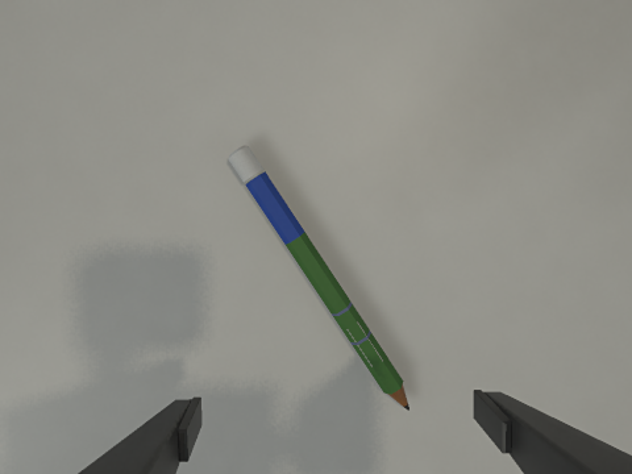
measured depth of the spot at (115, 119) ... 17.1 centimeters.
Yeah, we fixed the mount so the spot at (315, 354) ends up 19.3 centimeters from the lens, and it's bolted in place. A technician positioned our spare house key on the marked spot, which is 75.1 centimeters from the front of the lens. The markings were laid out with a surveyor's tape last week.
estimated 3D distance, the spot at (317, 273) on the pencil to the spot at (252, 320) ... 3.7 centimeters.
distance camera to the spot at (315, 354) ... 19.3 centimeters.
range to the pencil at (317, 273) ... 18 centimeters.
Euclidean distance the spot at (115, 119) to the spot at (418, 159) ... 12.5 centimeters.
